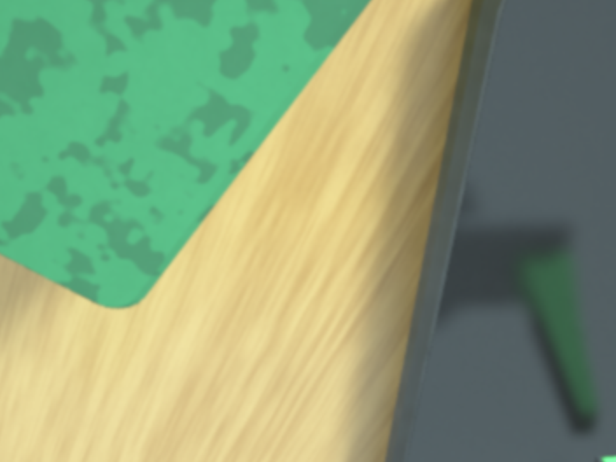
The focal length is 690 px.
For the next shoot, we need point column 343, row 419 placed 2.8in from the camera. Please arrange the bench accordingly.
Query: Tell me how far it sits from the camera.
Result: 4.7in
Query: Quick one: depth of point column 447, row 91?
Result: 3.5in
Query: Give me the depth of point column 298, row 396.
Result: 4.6in
